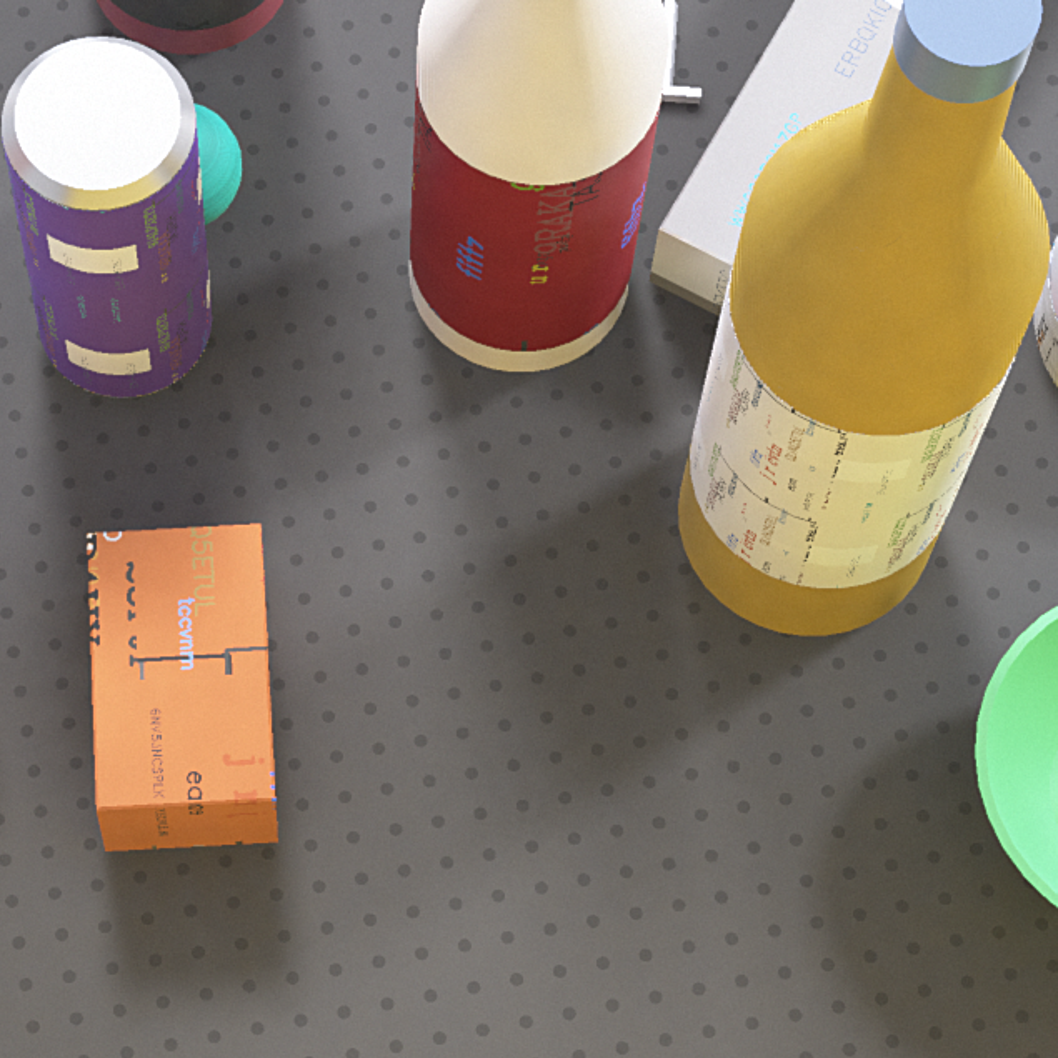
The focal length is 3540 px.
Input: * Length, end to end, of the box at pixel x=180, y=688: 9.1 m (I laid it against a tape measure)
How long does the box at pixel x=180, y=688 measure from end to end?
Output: 9.1 m can't be right. It looks like about 9.1 cm.
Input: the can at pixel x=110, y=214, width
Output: 5.2 cm
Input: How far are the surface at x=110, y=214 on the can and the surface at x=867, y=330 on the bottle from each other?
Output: 21.4 cm
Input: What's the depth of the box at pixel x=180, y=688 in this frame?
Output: 99.4 cm
